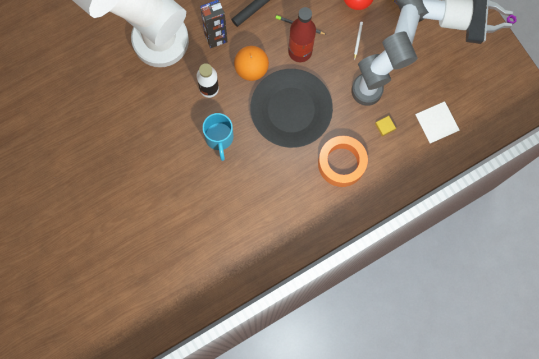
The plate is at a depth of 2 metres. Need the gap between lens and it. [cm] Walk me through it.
Distance from the camera = 200.0 cm (given)
So the depth is 200.0 cm.
